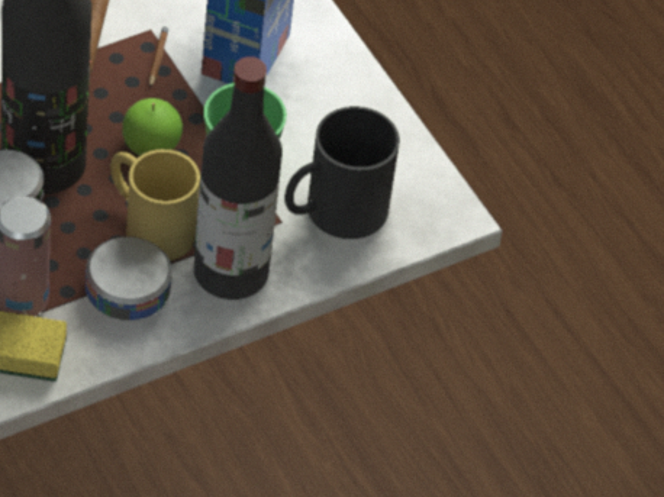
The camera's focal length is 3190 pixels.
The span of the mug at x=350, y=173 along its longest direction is 0.13 m.
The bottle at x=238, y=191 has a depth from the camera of 3.04 m.
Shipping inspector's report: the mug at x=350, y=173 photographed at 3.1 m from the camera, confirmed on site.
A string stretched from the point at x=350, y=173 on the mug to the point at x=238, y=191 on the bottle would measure 0.16 m.
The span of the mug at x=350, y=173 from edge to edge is 0.09 m.
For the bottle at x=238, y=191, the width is 0.07 m.
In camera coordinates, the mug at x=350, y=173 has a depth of 3.1 m.
